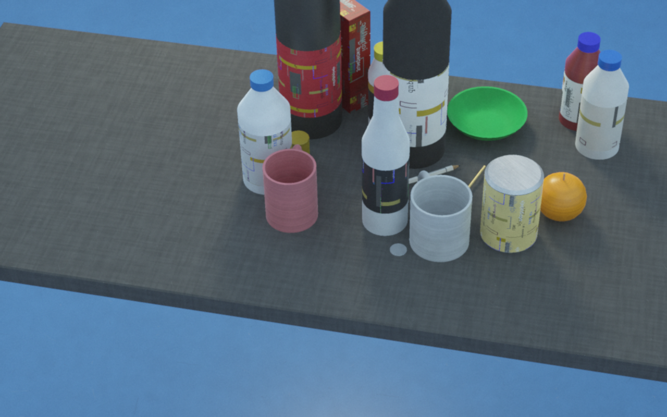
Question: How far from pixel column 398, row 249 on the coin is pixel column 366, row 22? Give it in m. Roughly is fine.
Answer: Roughly 0.3 m

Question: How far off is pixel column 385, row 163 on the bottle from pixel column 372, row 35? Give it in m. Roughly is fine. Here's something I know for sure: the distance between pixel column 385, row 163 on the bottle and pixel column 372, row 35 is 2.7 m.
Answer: 2.7 m

